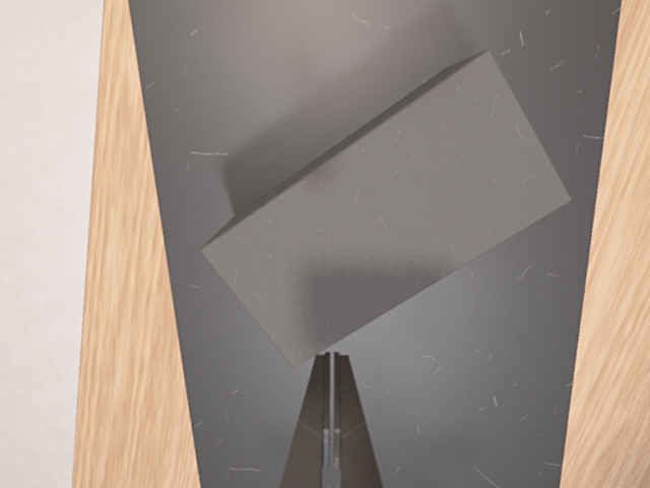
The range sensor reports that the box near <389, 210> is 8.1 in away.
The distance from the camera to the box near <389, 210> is 8.1 in.
